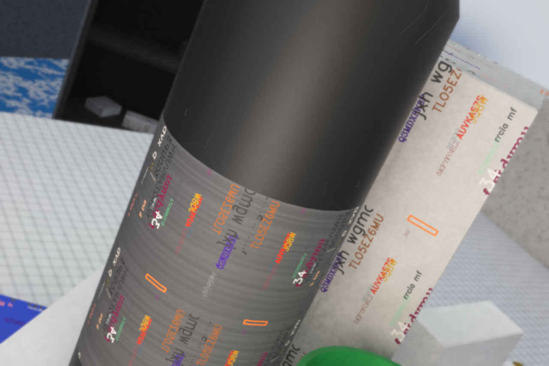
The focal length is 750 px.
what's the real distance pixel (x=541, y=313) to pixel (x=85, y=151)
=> 83 cm
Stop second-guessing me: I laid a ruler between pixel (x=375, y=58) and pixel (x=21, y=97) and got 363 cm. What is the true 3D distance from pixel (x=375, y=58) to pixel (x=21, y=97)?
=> 363 cm
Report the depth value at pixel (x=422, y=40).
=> 26 cm
